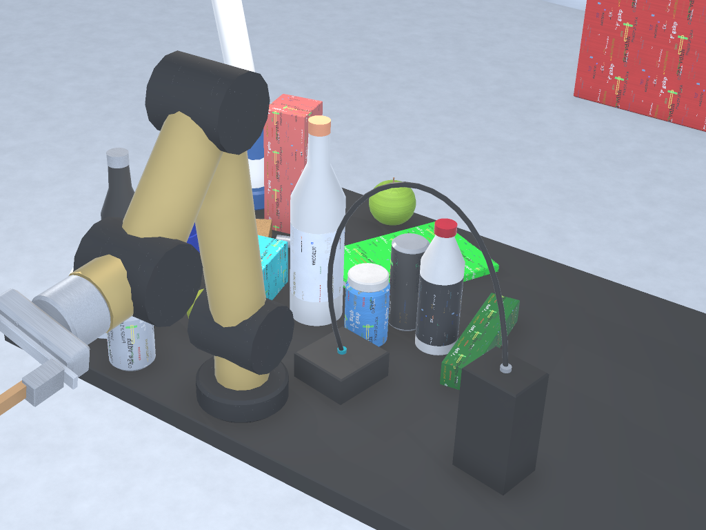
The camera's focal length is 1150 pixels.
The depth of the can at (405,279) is 159 centimetres.
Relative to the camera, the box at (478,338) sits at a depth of 156 centimetres.
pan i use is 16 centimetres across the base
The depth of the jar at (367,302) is 154 centimetres.
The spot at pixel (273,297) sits 169 centimetres from the camera.
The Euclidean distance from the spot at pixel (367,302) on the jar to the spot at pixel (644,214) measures 190 centimetres.
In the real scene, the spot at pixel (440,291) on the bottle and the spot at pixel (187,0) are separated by 350 centimetres, point to point.
